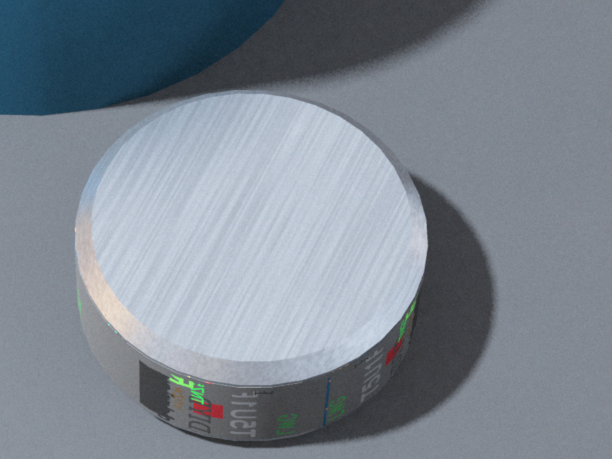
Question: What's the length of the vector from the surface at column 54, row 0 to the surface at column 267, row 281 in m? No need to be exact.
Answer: 0.09 m

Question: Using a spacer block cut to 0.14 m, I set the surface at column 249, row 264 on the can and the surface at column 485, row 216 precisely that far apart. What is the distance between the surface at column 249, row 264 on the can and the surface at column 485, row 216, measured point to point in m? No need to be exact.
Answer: 0.14 m

